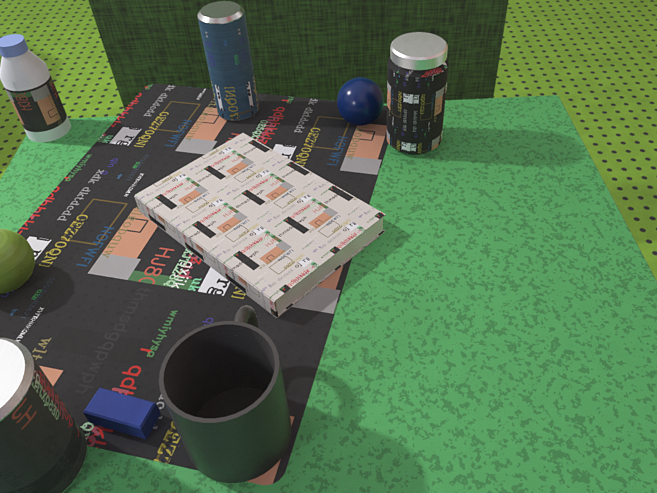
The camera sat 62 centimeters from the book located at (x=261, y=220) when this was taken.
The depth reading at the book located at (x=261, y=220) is 62 centimeters.
